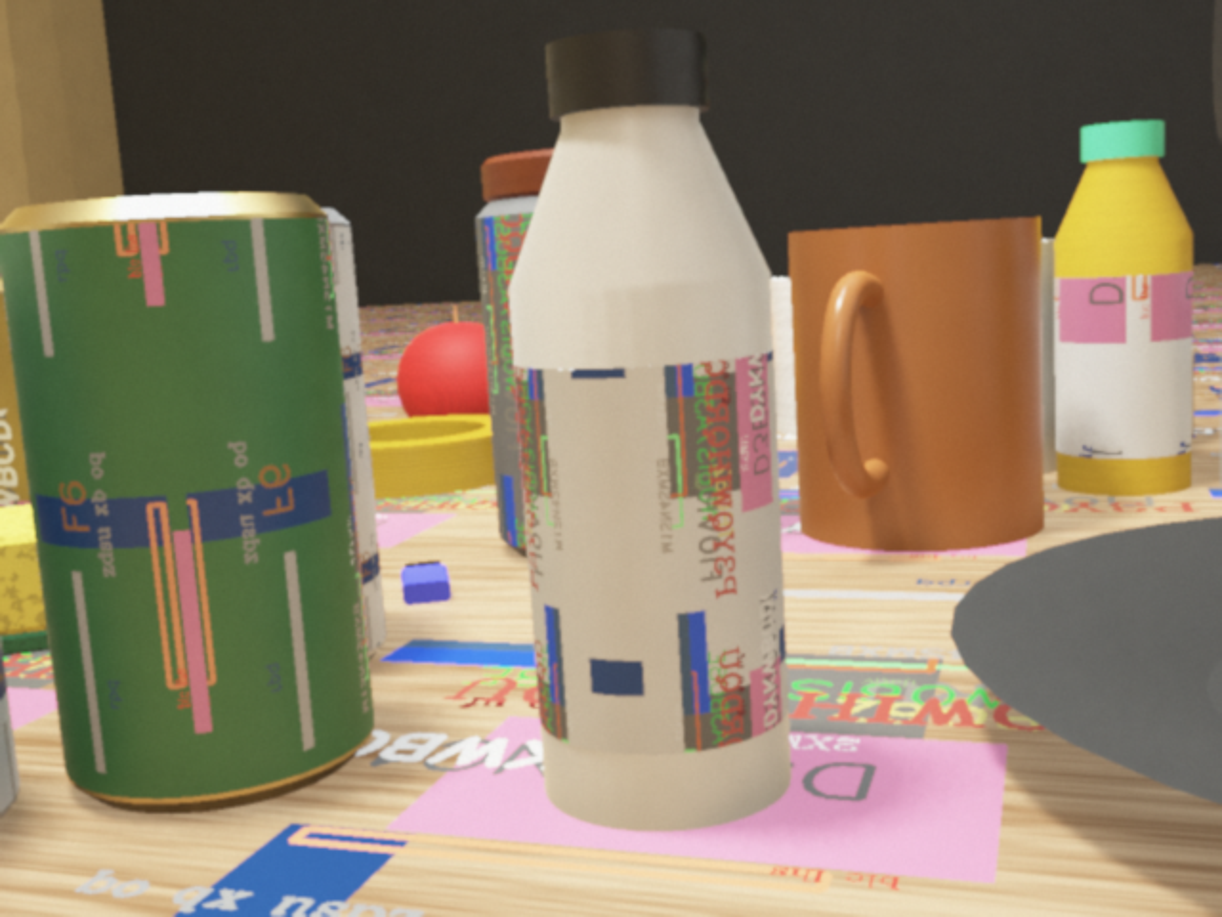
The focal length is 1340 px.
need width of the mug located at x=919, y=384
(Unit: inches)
Roughly 3.3 in
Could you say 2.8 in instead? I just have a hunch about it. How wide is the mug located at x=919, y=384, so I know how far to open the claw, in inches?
Roughly 3.3 in
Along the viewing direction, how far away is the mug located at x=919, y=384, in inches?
Roughly 17.4 in
